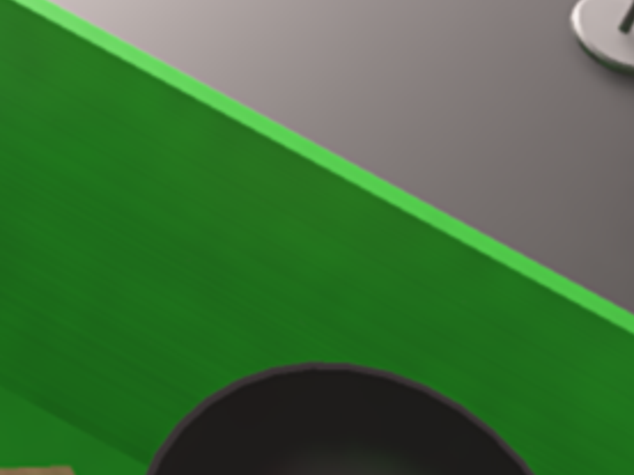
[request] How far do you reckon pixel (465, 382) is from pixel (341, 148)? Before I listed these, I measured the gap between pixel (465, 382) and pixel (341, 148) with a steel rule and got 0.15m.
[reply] You said it's 0.15m.
